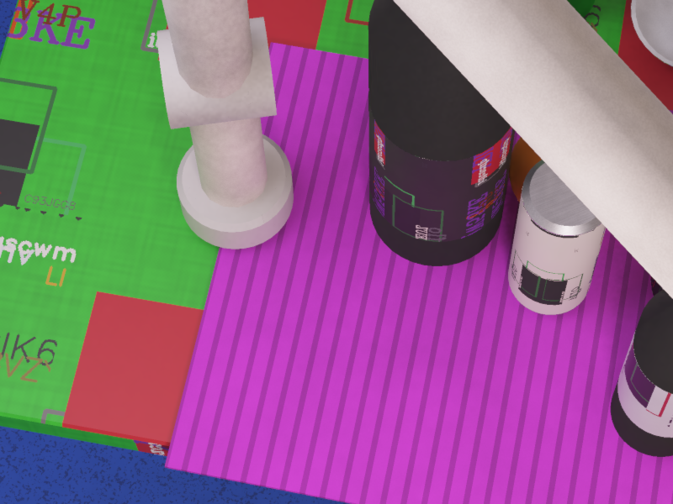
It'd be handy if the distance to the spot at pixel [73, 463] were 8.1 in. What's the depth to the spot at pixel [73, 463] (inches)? 82.6 in
